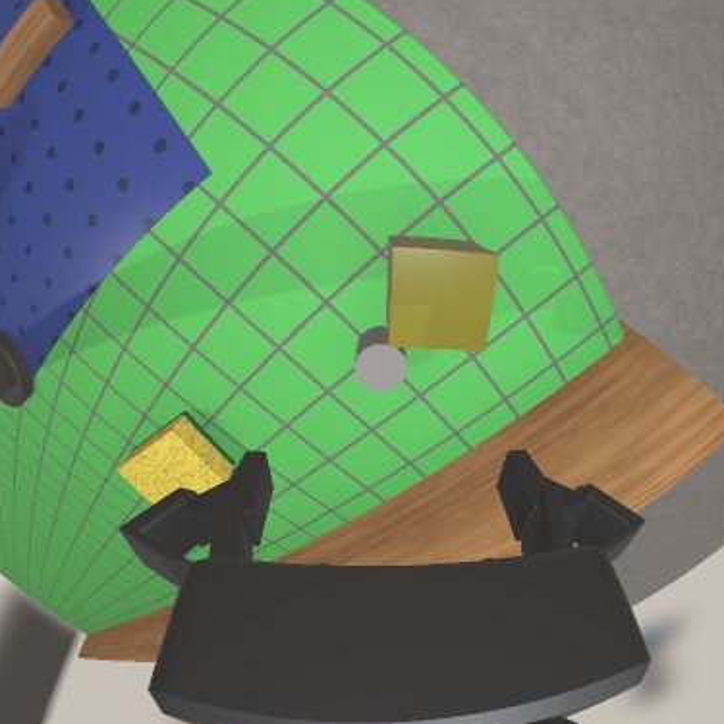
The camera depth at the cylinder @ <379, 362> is 22.4 centimetres.
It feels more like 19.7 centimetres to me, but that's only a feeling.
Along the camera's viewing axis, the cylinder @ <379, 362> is 22.4 centimetres out.
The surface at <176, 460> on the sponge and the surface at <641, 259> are 136.8 centimetres apart.
